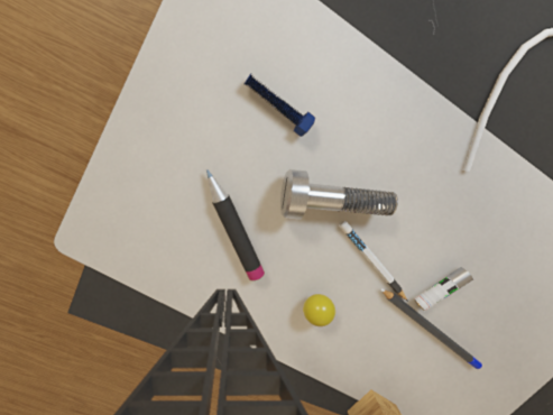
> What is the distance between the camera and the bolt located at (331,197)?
approx. 9.1 inches
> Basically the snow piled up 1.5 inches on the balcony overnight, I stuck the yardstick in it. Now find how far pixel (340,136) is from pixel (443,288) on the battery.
approx. 6.6 inches
